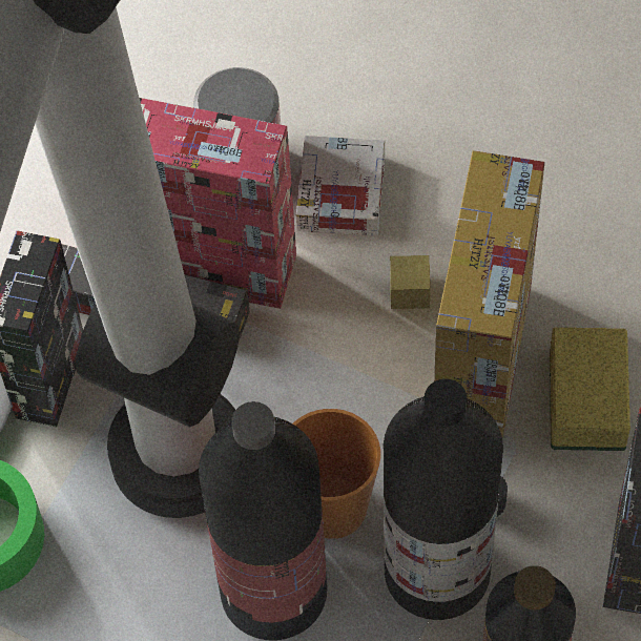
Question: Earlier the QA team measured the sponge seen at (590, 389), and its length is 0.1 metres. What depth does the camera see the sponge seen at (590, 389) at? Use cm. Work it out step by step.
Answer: Actual size = 10.0 cm (as stated)
Edges: (590, 328), (590, 450)
Size in the image = 450 - 328 = 122 px
Focal length ≈ 2250 px
Depth = focal length * actual size / size in the image = 2250 * 10.0 / 122 = 184.4 cm
